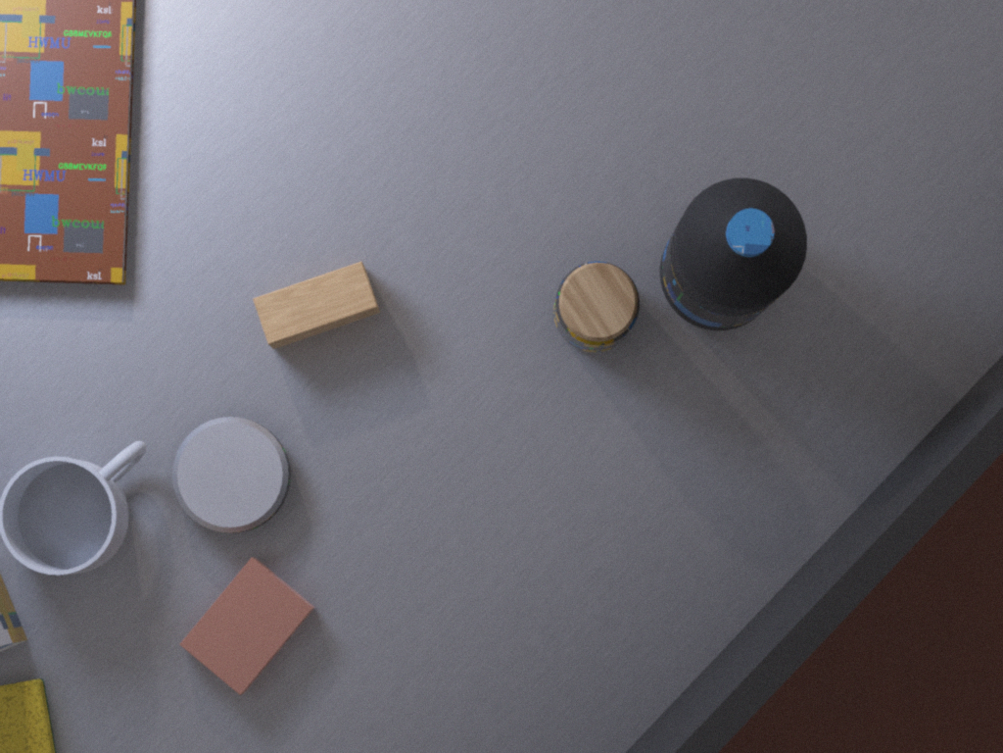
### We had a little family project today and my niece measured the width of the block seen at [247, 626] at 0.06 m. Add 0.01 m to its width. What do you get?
0.07 m

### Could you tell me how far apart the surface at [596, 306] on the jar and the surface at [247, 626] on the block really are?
around 0.36 m

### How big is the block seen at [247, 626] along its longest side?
around 0.08 m

